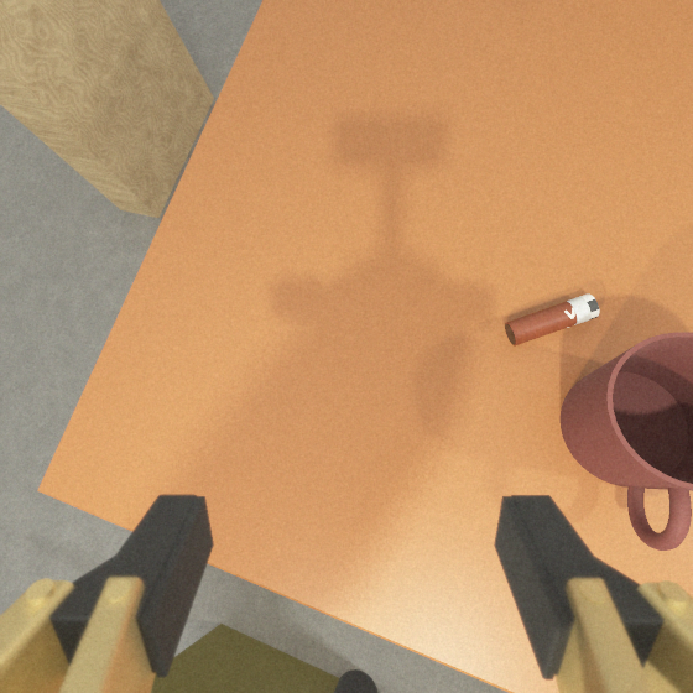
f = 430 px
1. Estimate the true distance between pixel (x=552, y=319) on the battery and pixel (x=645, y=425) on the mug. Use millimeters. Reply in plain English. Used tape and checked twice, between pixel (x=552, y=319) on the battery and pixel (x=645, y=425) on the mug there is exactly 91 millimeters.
Using the given value, 91 millimeters.
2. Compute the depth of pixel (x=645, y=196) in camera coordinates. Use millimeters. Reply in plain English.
338 millimeters from the camera.
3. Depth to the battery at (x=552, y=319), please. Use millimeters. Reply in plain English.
That's 306 millimeters.
